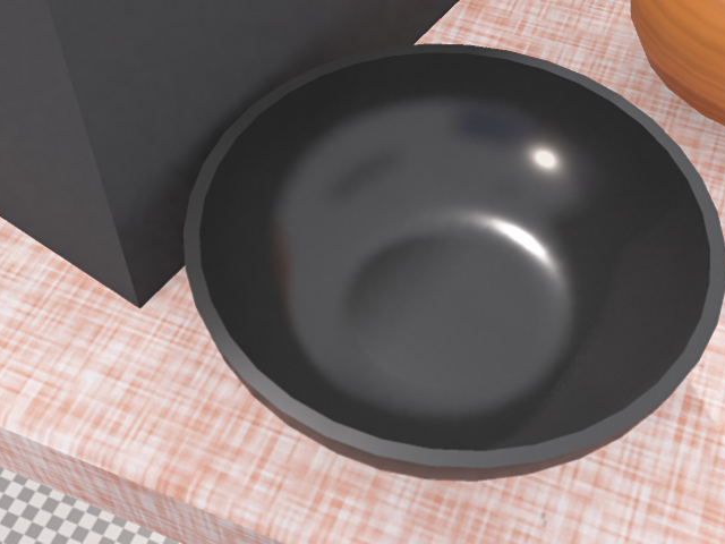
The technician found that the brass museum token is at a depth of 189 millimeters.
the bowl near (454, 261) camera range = 225 millimeters
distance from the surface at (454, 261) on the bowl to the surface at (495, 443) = 49 millimeters
